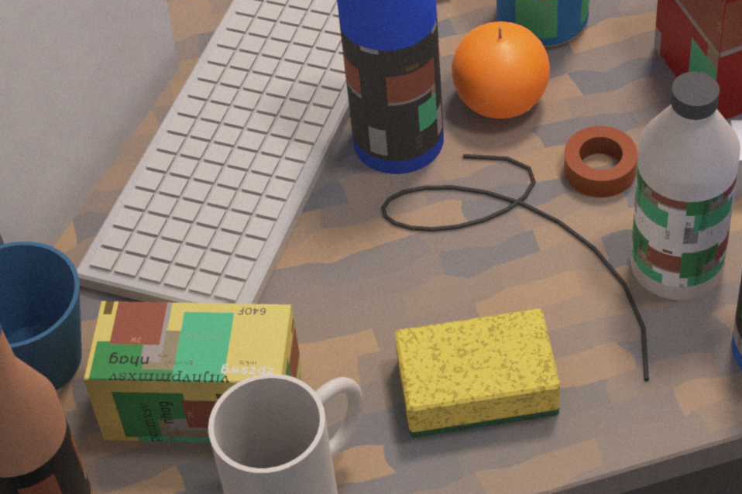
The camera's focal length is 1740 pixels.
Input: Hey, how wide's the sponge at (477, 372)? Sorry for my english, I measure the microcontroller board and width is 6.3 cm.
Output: 7.2 cm
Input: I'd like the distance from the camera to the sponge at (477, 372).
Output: 113.5 cm
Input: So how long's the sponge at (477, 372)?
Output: 10.2 cm
